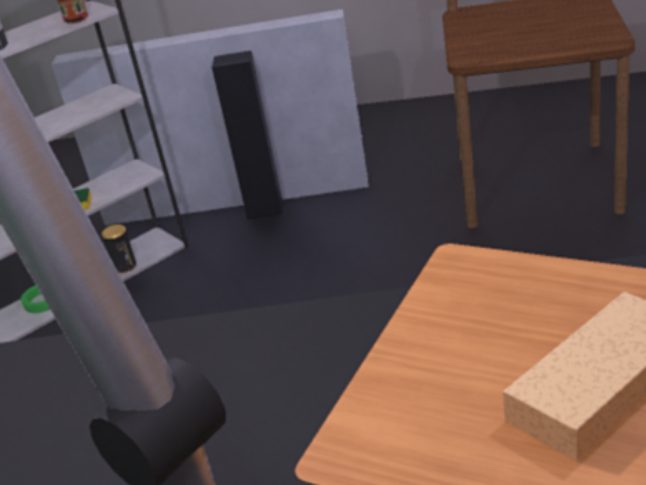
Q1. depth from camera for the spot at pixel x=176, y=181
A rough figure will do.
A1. 271 centimeters

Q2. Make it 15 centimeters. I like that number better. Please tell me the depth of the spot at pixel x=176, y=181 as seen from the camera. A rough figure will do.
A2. 271 centimeters

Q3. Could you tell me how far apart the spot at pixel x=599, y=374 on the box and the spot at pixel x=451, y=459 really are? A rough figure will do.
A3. 13 centimeters

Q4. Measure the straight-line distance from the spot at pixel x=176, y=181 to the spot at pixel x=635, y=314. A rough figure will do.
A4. 208 centimeters

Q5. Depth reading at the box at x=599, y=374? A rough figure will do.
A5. 72 centimeters

